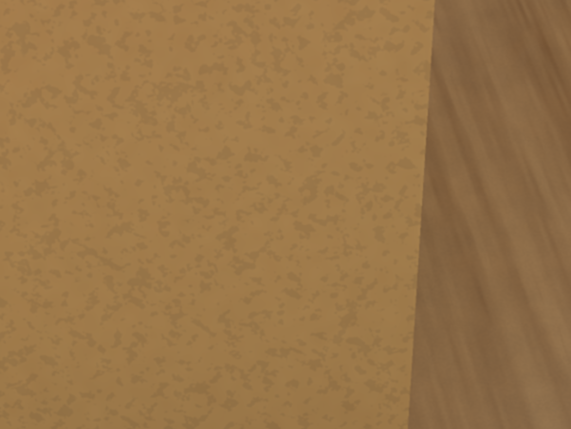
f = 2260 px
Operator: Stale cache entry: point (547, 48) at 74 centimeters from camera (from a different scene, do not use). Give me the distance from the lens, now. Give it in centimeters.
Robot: 81.8
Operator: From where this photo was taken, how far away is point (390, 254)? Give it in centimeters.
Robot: 57.4
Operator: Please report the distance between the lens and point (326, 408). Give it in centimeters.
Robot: 60.5
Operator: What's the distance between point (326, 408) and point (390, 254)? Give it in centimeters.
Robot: 5.4
